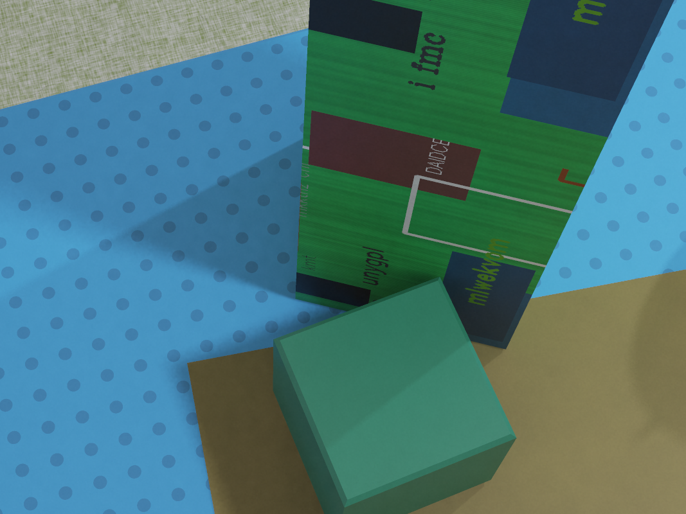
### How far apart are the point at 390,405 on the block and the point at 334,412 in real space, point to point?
1.6 centimeters

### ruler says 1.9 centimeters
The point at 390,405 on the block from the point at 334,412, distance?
1.9 centimeters

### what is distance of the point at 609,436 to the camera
53.9 centimeters

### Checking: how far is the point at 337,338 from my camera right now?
48.3 centimeters

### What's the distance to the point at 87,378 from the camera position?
53.9 centimeters

